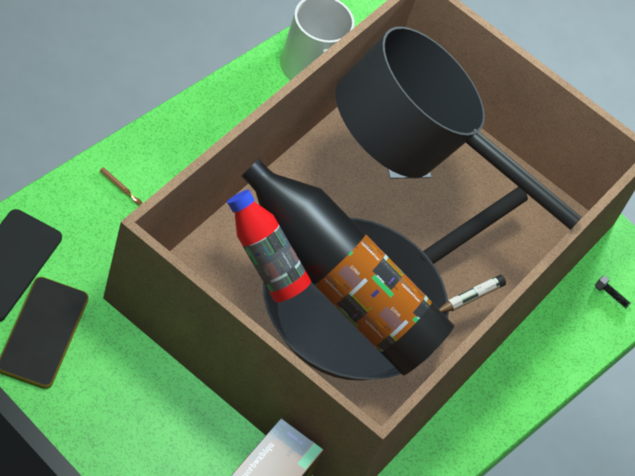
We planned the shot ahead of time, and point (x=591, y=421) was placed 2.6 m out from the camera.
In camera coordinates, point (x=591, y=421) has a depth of 2.6 m.
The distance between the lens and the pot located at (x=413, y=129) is 1.87 m.
